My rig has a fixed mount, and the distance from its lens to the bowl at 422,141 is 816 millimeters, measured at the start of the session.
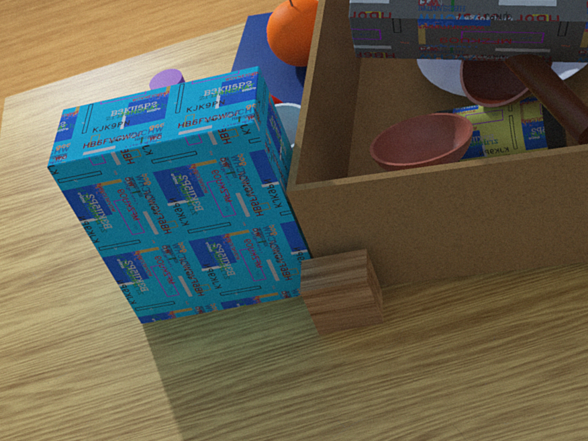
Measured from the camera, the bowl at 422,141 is 816 millimeters away.
